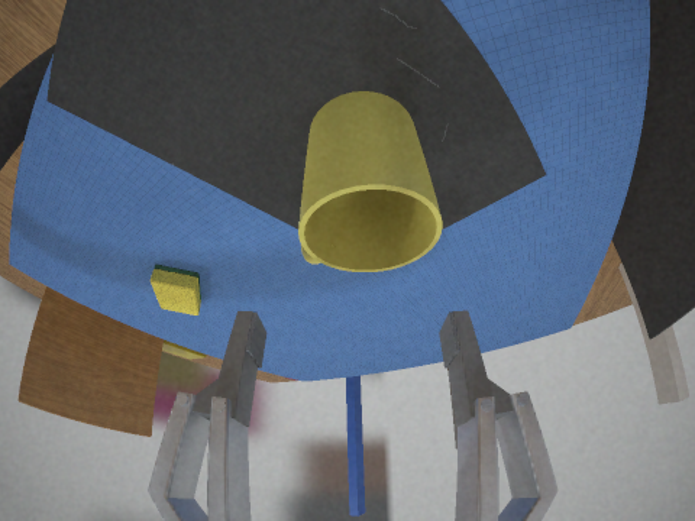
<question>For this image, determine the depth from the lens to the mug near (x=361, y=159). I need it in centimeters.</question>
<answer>13.8 cm</answer>
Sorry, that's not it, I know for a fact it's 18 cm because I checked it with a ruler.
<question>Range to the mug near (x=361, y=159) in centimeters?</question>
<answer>18 cm</answer>
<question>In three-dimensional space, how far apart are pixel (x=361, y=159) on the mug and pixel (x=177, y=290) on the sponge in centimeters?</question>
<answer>42.9 cm</answer>
